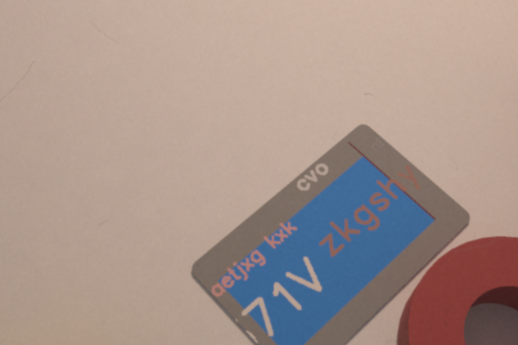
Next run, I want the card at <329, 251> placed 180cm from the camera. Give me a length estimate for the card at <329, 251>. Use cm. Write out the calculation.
Distance ≈ 22.1 cm
Endpoints: (243, 328), (412, 164)
Size in pixels = √((412 − 243)² + (328 − 164)²) = 235 px
Focal length ≈ 640 px
Real size = distance × size in pixels / focal length = 22.1 × 235 / 640 = 8.1 cm
